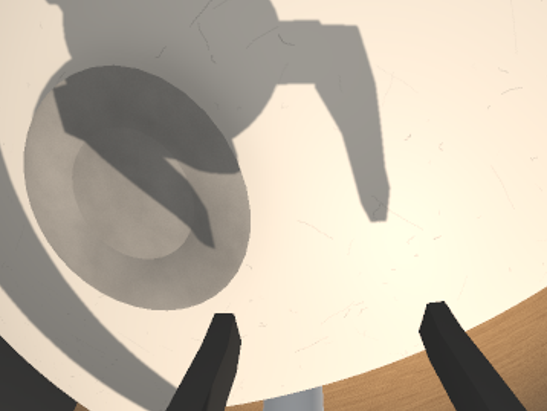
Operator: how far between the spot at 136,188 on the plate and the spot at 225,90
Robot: Roughly 7 centimeters.
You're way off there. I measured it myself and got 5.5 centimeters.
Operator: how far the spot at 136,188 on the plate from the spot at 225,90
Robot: The answer is 5.5 centimeters.
